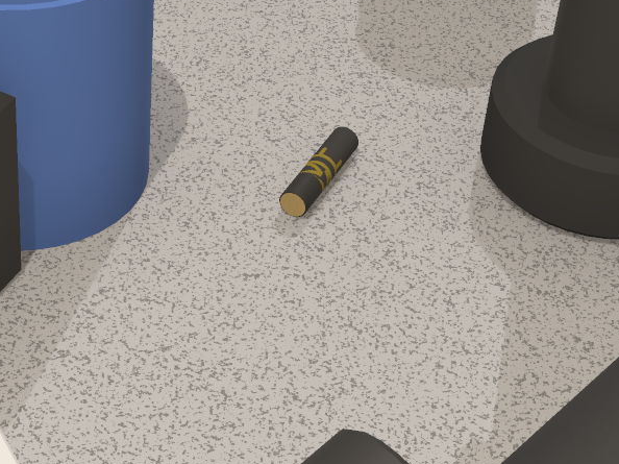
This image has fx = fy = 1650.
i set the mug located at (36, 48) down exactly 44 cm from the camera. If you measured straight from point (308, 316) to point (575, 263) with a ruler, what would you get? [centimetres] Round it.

Around 9 cm

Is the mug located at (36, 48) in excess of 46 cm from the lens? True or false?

False

